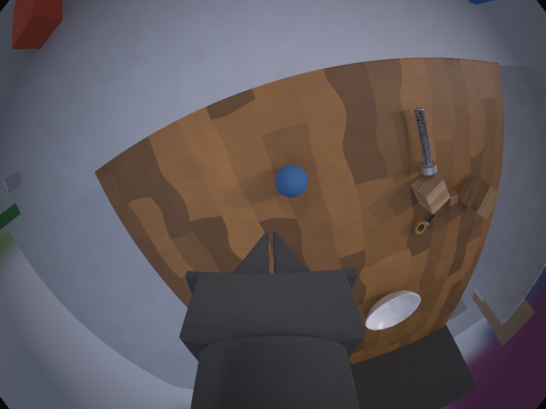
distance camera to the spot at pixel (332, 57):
75 centimeters
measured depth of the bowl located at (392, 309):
44 centimeters
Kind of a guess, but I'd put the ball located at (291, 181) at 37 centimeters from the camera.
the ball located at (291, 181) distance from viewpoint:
24 centimeters
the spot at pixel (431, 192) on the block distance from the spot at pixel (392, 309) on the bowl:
37 centimeters
